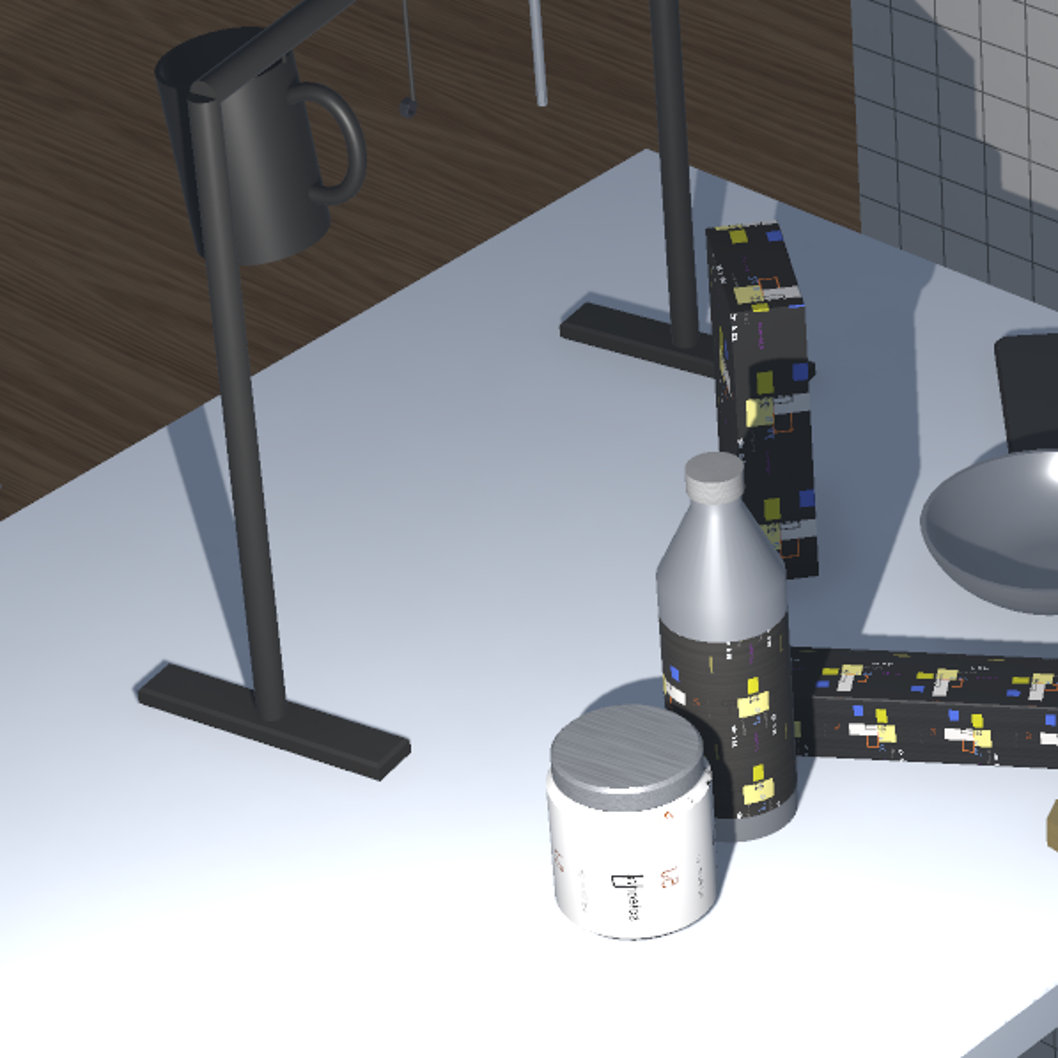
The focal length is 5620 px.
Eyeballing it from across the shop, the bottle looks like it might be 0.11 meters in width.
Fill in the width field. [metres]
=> Maybe 0.07 meters.
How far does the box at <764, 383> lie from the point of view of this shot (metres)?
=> Roughly 3.07 meters from the viewpoint.
